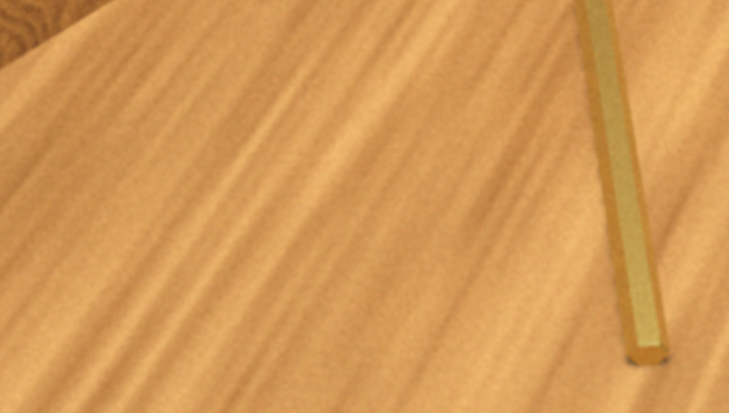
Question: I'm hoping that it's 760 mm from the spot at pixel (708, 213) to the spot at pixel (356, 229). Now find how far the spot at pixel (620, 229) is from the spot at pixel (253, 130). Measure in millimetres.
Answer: Close to 53 mm.

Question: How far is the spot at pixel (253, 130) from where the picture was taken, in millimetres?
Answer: The depth is 239 mm.

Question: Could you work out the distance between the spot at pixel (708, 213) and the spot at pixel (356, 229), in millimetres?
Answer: Straight line: 45 mm.

